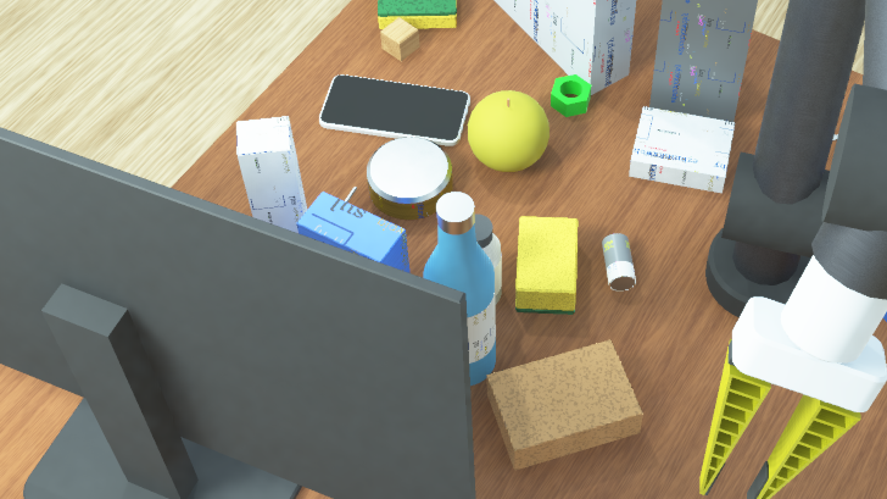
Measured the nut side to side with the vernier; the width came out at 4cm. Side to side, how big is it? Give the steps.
Physical span ~ 4.0 cm (from the question)
No estimate is needed, so the answer is 4.0 cm.
